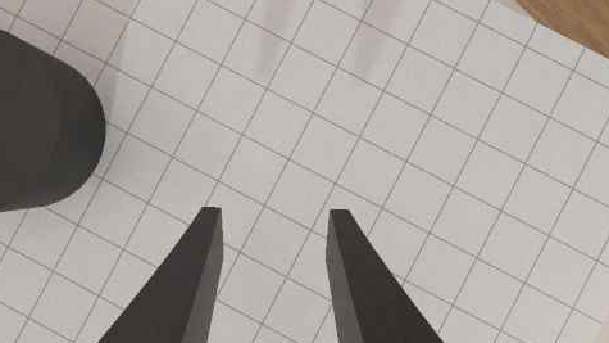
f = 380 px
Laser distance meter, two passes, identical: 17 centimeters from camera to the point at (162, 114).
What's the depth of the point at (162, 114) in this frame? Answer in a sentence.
The answer is 17 centimeters.
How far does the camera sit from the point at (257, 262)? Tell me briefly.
17.2 centimeters.
